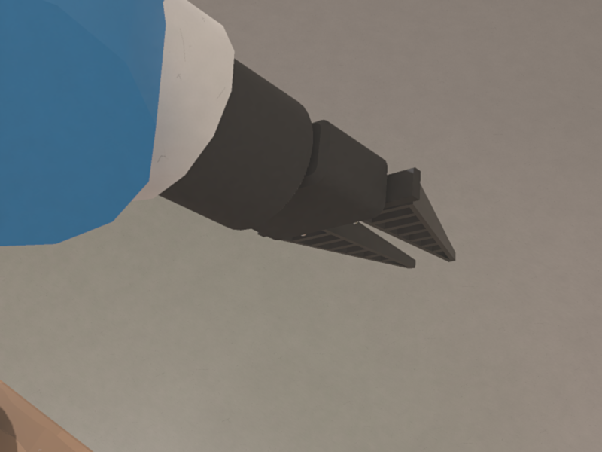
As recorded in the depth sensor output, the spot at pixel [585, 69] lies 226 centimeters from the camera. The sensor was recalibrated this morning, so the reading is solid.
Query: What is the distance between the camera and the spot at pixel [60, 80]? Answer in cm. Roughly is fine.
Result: 20 centimeters
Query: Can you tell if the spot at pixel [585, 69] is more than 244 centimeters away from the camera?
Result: no
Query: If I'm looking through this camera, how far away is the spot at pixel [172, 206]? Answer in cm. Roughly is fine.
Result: 186 centimeters
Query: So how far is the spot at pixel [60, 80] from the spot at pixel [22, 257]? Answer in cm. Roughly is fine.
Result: 165 centimeters
